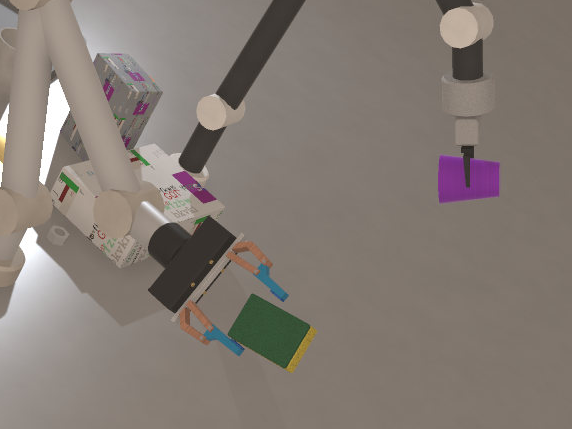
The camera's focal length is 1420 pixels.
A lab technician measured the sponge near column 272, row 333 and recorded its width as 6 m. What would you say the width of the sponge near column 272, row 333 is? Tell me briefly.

It looks closer to 6 cm, so I'd double-check that 6 m.

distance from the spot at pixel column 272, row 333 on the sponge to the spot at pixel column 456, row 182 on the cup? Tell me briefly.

Close to 49 cm.

